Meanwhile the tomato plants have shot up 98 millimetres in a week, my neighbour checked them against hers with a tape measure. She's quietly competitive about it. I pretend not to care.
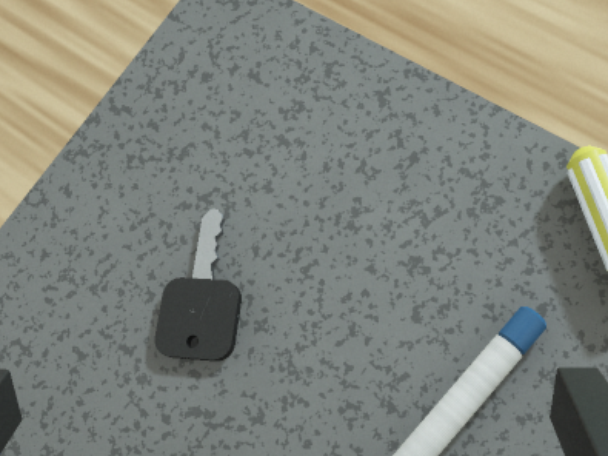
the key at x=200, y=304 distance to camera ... 225 millimetres
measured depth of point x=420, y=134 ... 231 millimetres
